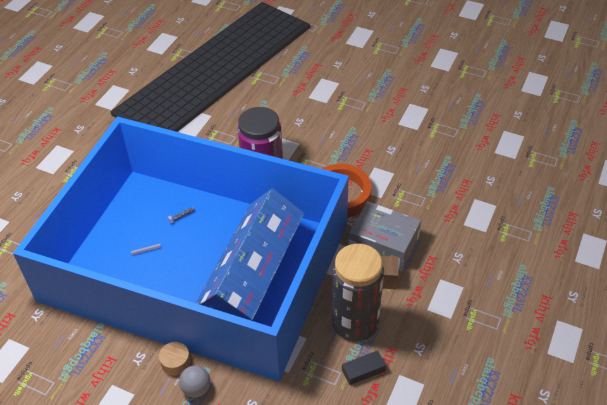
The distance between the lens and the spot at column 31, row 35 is 166 cm.
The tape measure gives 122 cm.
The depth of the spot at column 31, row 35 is 122 cm.
